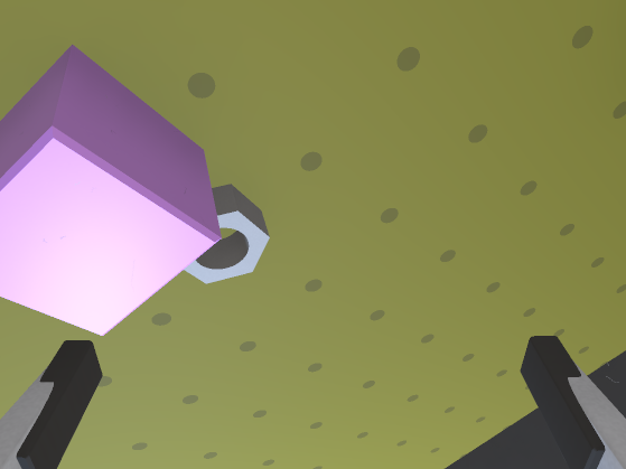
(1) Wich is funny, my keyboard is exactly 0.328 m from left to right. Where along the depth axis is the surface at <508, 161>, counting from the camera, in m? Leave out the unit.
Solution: 0.214
